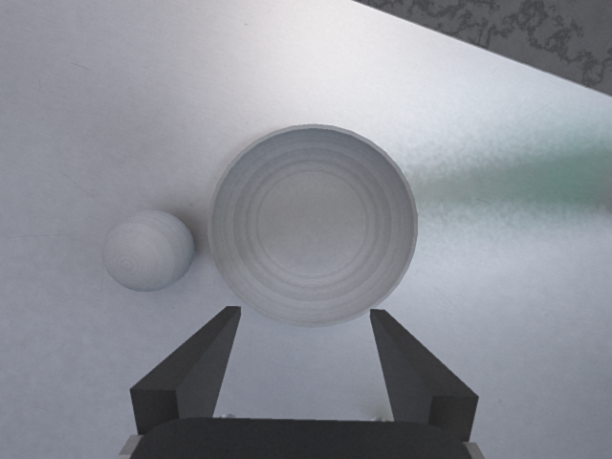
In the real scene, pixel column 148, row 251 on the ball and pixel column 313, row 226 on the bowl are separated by 0.132 m, point to point.
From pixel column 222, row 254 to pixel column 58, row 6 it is 0.23 m.
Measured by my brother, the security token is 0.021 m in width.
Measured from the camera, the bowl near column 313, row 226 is 0.261 m away.
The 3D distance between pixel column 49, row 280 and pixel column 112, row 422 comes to 0.175 m.
